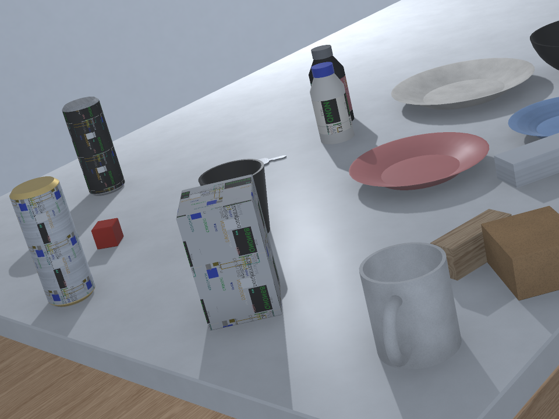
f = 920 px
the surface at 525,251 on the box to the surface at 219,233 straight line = 26.6 centimetres
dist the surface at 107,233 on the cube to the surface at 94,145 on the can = 21.2 centimetres
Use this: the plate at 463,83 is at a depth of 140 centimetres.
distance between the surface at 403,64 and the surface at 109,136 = 56.7 centimetres
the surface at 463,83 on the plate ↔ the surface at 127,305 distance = 68.8 centimetres
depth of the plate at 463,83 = 140 centimetres
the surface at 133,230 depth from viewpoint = 116.1 centimetres
